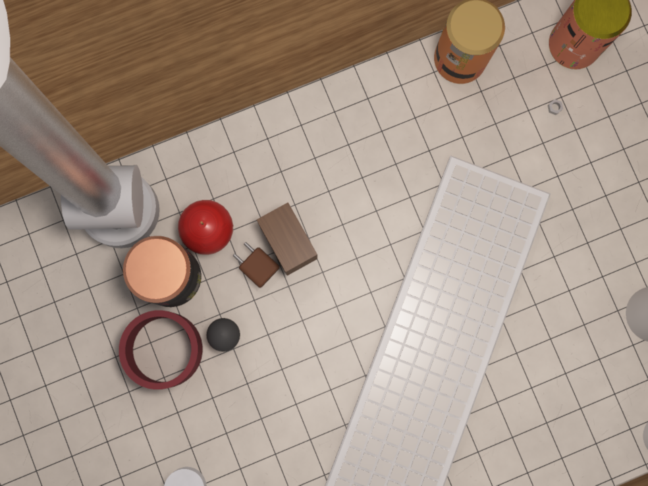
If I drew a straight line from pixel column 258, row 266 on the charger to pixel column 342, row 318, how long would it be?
Looks like 120 mm.

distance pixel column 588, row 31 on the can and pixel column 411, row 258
Estimated: 329 mm.

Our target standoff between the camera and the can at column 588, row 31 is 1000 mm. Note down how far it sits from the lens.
About 1050 mm from the camera.

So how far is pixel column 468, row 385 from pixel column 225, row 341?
That's roughly 290 mm.

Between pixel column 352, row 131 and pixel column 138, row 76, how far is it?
It comes to 1039 mm.

